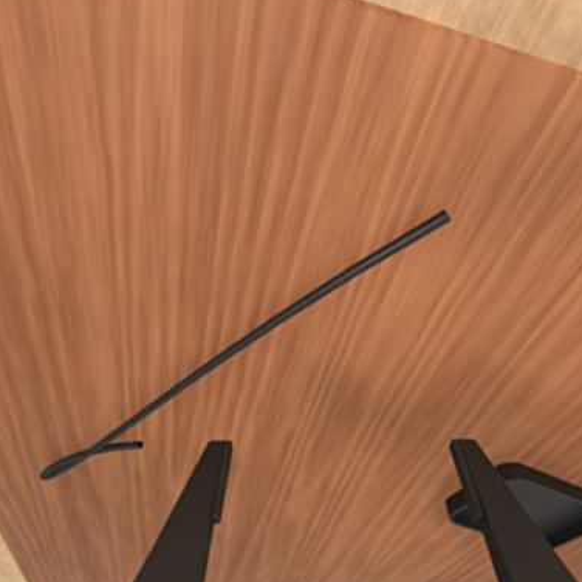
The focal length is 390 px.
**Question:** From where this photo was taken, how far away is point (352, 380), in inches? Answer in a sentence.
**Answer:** The distance from the camera to point (352, 380) is 8.3 inches.

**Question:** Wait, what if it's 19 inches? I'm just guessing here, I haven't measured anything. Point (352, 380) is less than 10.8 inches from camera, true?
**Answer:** yes

